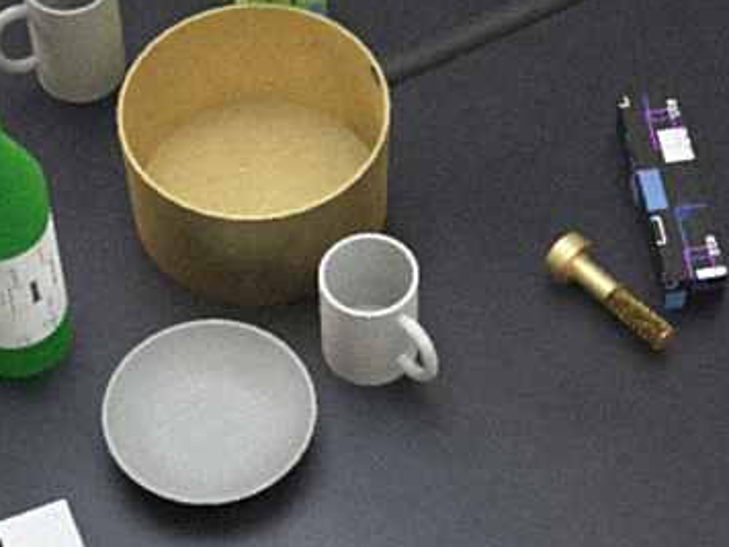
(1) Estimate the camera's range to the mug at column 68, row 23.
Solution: 2.02 metres
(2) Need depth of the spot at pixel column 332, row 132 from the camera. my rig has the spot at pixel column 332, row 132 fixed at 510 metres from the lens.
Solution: 510 metres can't be right. It looks like about 2.08 metres.
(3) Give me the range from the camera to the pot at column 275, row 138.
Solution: 2.07 metres
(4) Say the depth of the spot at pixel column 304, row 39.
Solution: 2.03 metres
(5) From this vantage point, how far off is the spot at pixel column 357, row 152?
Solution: 2.07 metres
